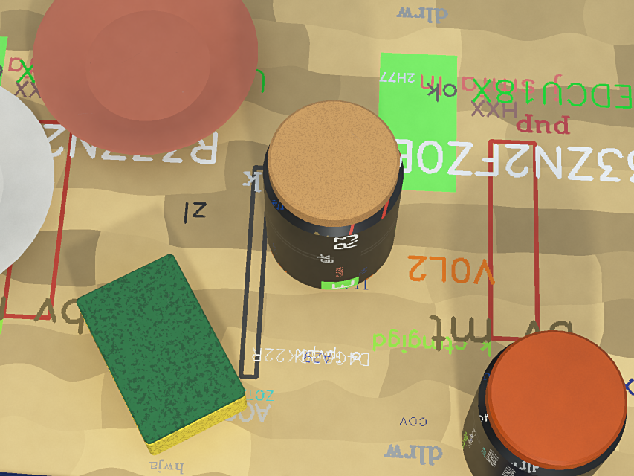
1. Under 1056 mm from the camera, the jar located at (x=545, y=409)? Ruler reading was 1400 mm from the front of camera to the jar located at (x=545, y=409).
No.
